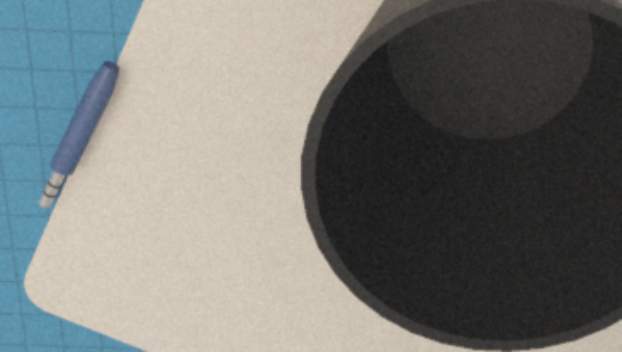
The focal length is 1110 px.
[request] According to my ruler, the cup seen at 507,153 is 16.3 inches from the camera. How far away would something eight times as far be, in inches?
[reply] That comes to 130.4 inches.
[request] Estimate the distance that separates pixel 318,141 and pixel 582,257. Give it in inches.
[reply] I get 4 inches.
